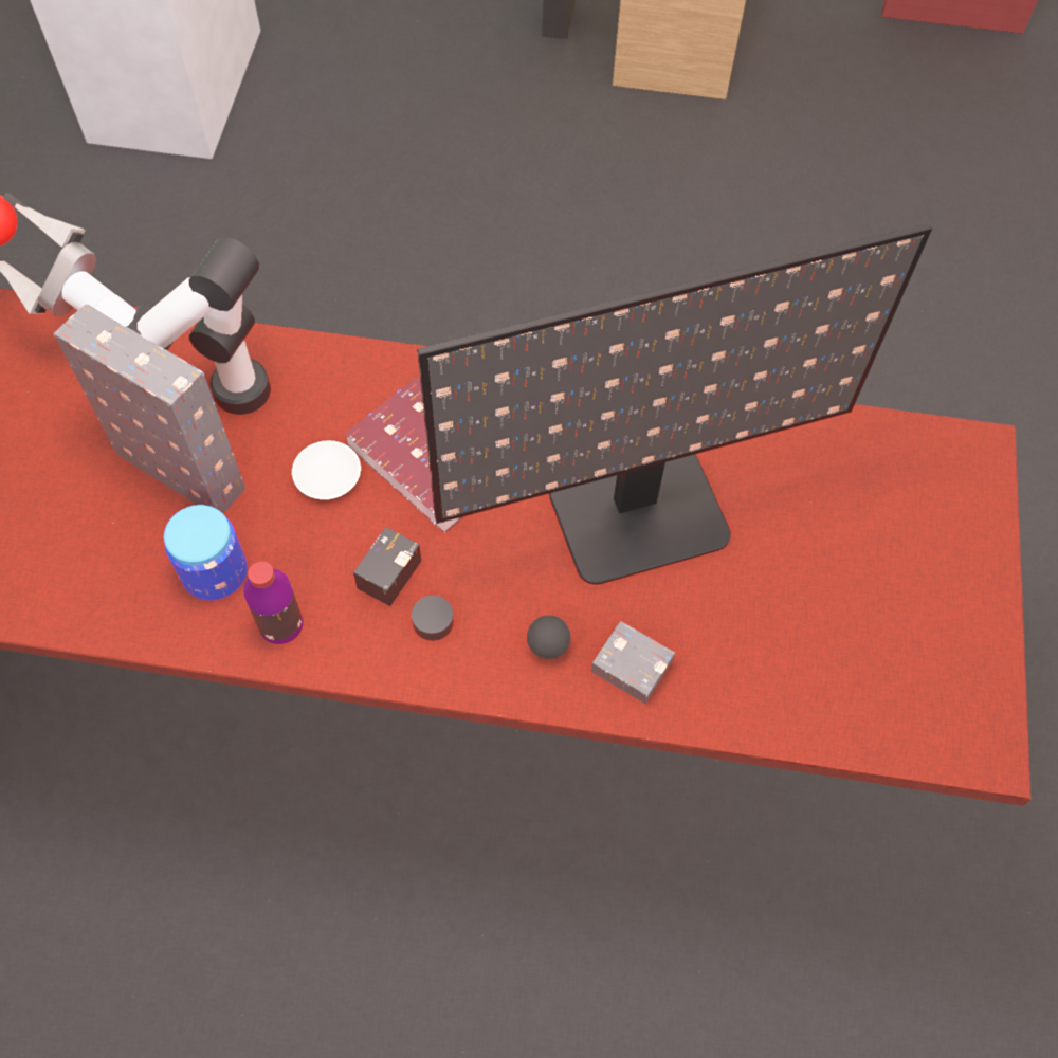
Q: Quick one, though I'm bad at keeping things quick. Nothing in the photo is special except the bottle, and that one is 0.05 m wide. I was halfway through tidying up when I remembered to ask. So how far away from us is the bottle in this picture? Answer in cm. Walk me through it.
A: Physical span ≈ 5.0 cm (given)
Endpoints: (251, 611), (293, 593)
Span in pixels = √((293 − 251)² + (611 − 593)²) = 46 px
Focal length ≈ 1230 px
Depth = focal length × physical span ÷ span in pixels = 1230 × 5.0 ÷ 46 = 133.7 cm
